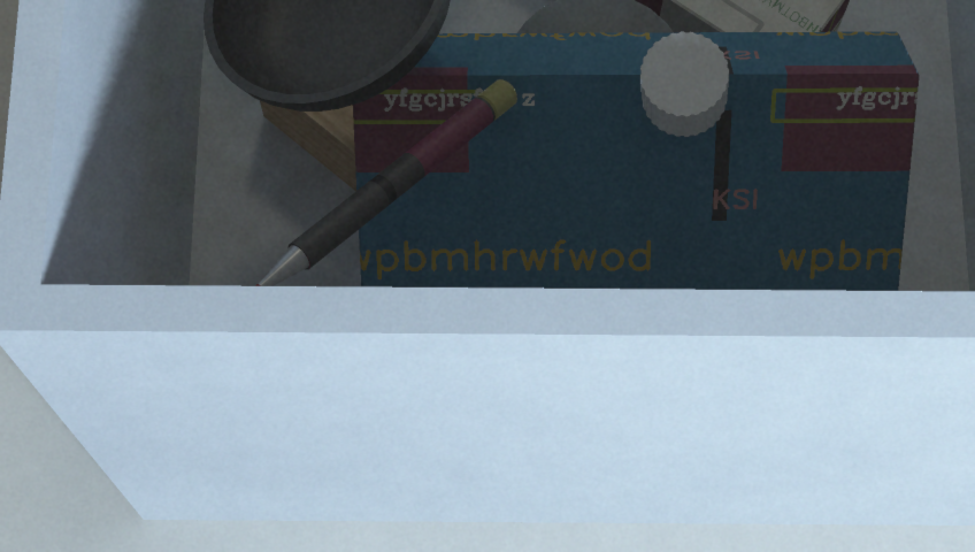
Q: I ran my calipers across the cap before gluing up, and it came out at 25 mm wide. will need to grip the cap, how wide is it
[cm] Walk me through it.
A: Actual size ≈ 2.5 cm (your figure)
No estimate is needed, so the answer is 2.5 cm.
